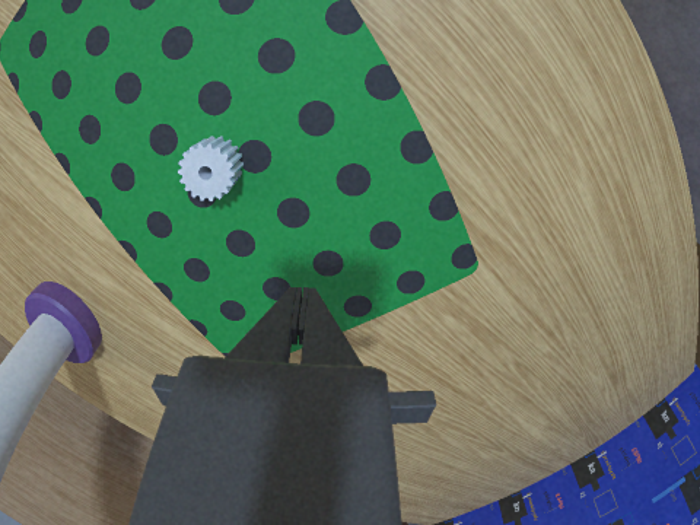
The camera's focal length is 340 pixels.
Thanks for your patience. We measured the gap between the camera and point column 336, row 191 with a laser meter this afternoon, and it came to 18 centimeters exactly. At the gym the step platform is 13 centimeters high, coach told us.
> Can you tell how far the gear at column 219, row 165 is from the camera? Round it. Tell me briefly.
Depth: 15 centimeters.
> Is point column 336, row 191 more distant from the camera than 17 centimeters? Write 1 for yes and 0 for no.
1
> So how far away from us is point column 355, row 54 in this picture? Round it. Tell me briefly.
14 centimeters.
